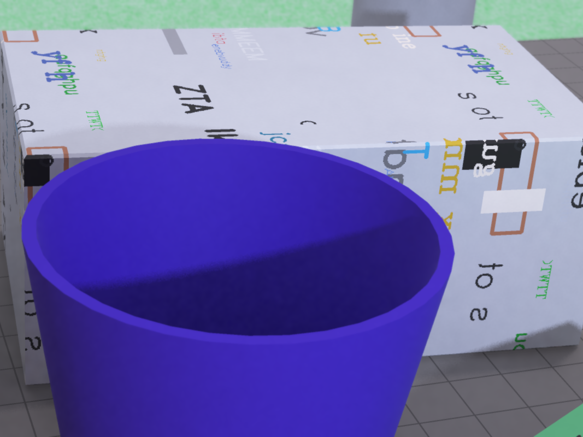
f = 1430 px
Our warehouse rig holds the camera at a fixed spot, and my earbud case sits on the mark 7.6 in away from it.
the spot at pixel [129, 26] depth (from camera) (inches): 121.6
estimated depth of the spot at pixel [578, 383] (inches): 16.3
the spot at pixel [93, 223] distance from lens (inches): 12.8
